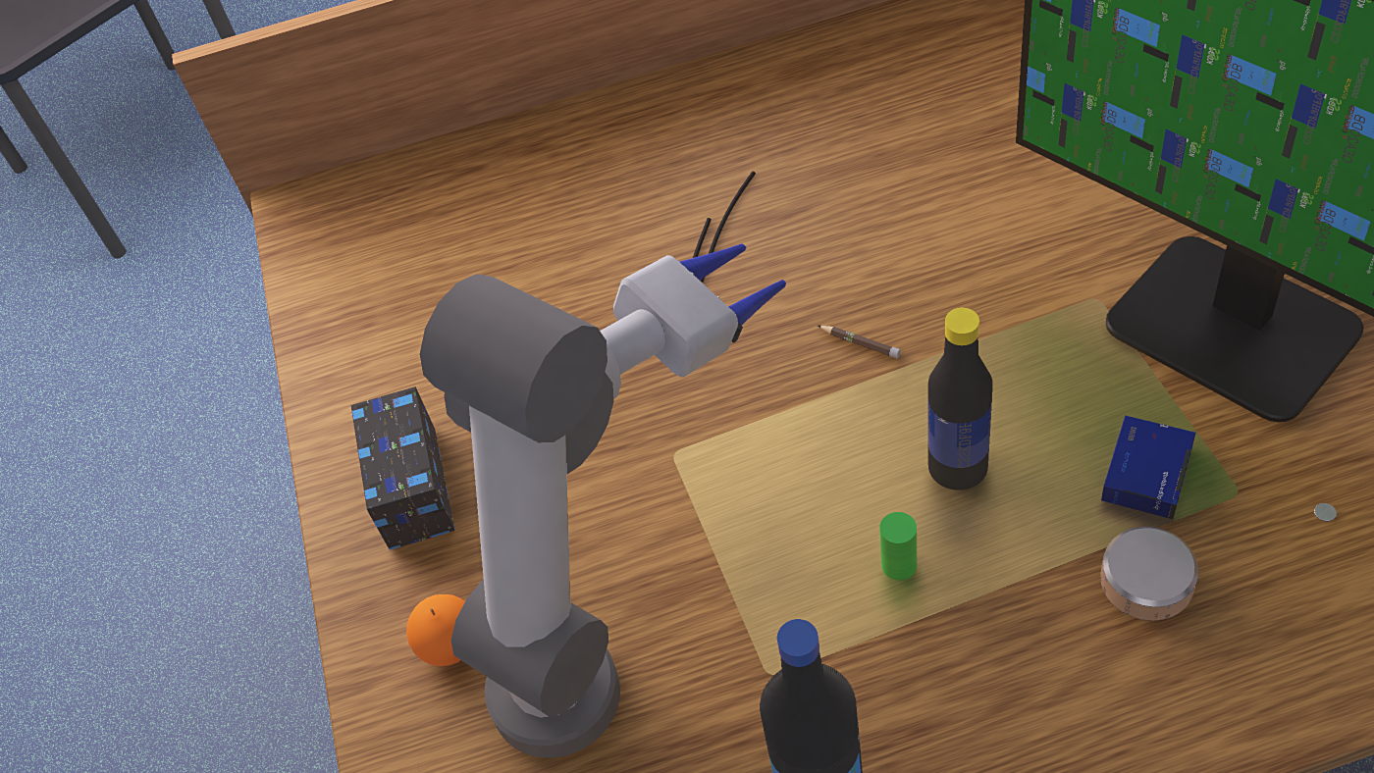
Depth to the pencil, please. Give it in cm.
160 cm.
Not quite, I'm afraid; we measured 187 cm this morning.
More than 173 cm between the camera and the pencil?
Yes.
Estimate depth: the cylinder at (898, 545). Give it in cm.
161 cm.
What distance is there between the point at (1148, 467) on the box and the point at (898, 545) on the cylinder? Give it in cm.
31 cm.
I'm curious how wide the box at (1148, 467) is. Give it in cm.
8 cm.
